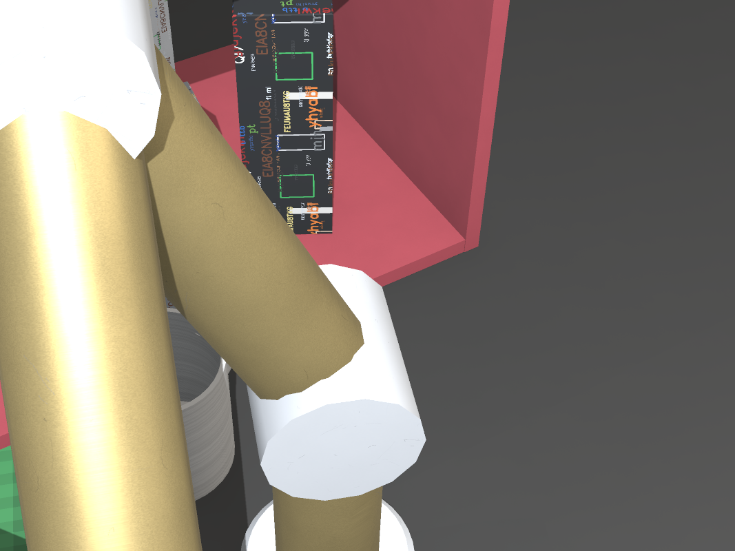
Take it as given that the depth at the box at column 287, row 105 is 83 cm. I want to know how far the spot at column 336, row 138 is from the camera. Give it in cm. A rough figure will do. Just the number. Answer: 100
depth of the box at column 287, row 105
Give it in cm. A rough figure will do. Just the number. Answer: 83
